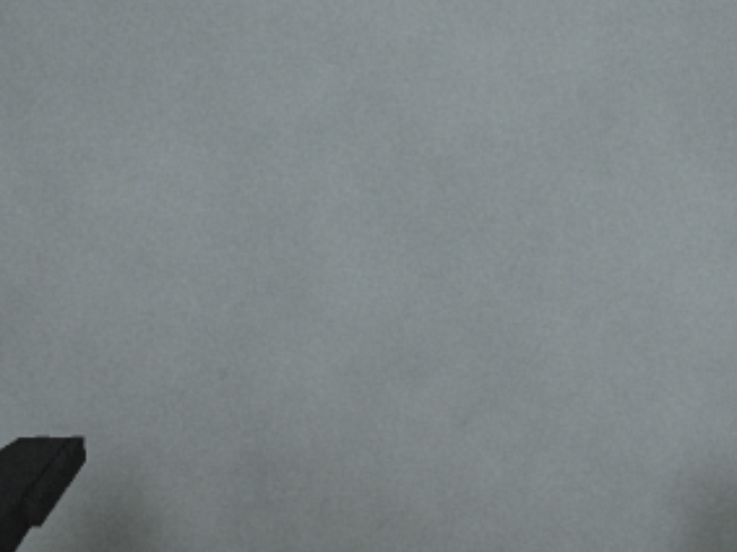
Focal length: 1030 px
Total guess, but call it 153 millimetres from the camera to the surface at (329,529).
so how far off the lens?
Measured from the camera, the surface at (329,529) is 203 millimetres away.

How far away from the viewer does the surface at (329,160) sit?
The distance from the camera to the surface at (329,160) is 182 millimetres.

